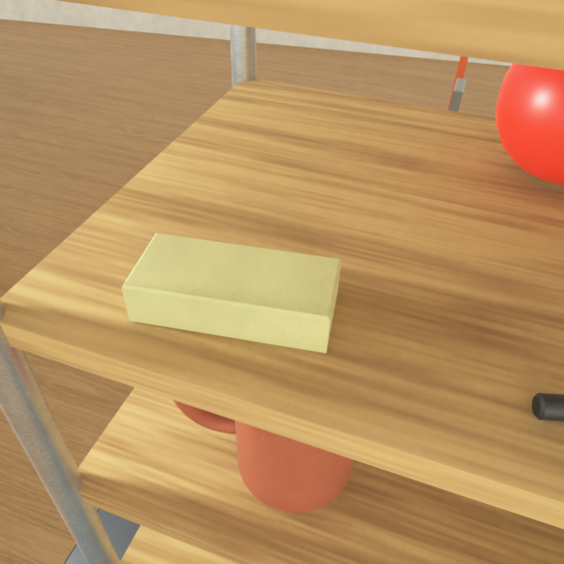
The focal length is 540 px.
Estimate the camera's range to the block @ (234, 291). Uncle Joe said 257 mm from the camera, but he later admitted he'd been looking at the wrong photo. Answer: Somewhere near 192 mm.
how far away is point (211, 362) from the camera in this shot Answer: I'd estimate 192 mm.
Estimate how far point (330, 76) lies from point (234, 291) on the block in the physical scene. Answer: ~3347 mm
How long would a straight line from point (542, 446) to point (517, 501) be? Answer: Around 19 mm, point to point.
